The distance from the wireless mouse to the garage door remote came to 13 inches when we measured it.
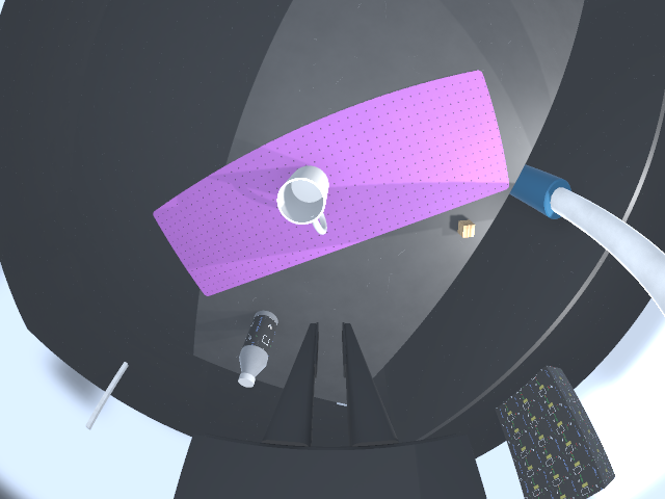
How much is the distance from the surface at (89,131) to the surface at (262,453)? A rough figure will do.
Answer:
80 inches
